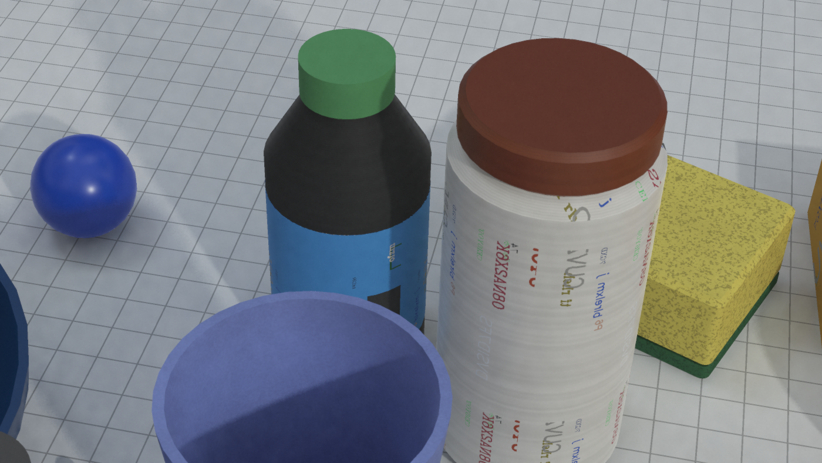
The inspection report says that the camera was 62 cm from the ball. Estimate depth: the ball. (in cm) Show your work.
Depth ≈ 62.0 cm (from the question)
There's nothing to calculate: the depth is 62.0 cm.
